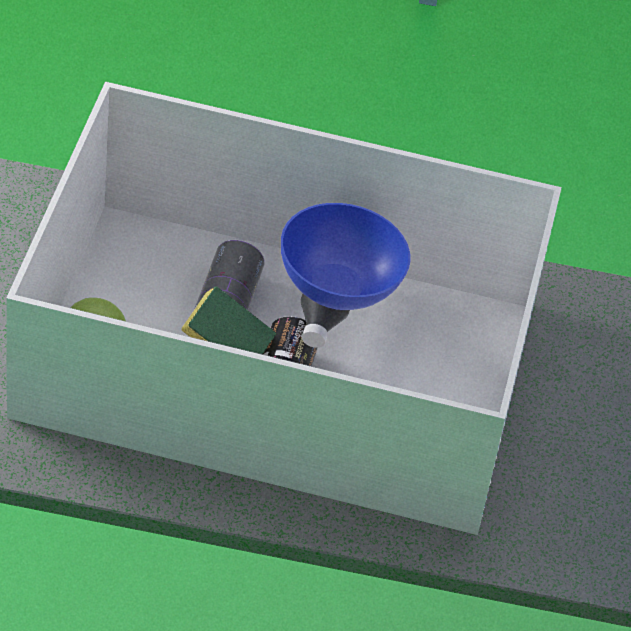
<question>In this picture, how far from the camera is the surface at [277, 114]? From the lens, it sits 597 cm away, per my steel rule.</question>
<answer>597 cm</answer>
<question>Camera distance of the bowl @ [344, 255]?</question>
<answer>About 390 cm</answer>
